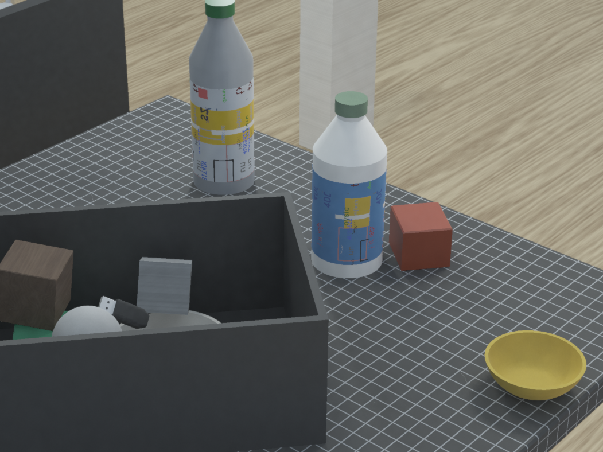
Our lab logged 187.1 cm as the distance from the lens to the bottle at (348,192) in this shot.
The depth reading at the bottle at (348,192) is 187.1 cm.
